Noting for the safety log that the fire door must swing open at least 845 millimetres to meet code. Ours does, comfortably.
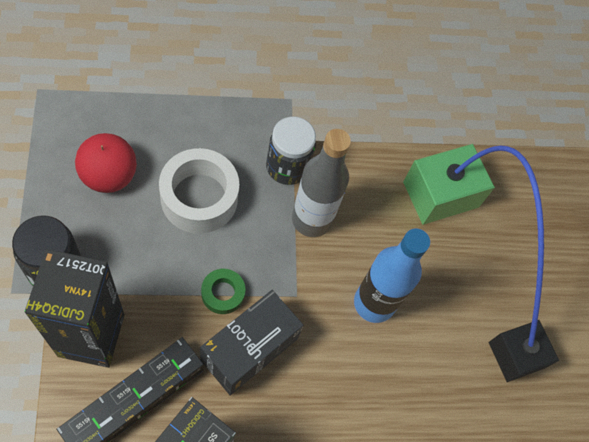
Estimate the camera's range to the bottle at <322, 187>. 962 millimetres
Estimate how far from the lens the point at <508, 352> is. 1014 millimetres
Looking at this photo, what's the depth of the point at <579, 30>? 2371 millimetres
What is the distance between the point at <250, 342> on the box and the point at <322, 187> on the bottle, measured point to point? 214 millimetres
